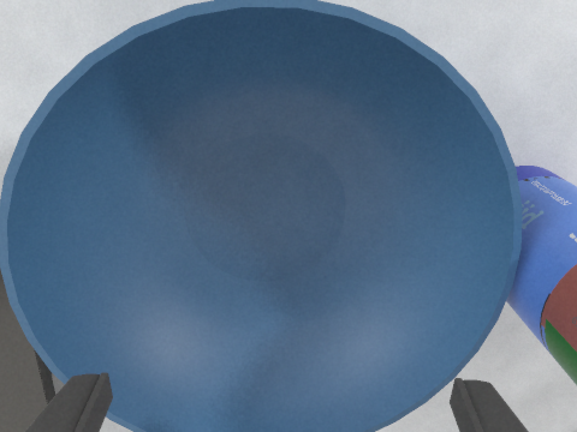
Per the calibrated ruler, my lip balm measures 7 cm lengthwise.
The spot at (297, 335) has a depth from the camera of 24 cm.
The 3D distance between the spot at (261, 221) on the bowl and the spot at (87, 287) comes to 8 cm.
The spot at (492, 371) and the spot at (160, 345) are 18 cm apart.
